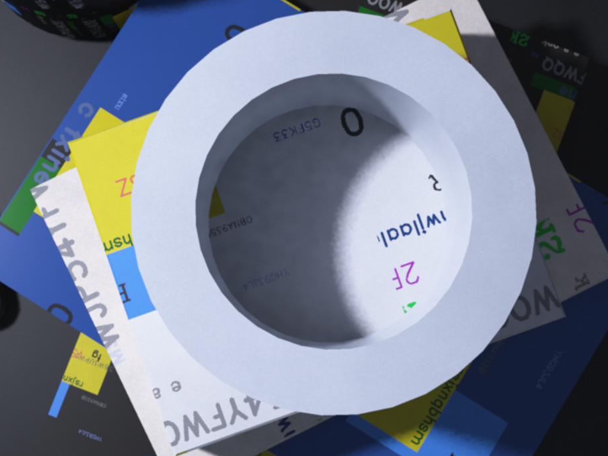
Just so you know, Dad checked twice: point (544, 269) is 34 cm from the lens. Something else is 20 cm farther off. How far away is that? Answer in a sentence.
That would be 54 cm.
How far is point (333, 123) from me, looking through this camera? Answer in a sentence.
That's 34.2 cm.
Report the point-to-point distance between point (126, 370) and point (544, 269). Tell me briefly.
Straight line: 14.5 cm.
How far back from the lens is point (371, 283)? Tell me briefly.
33.9 cm from the camera.
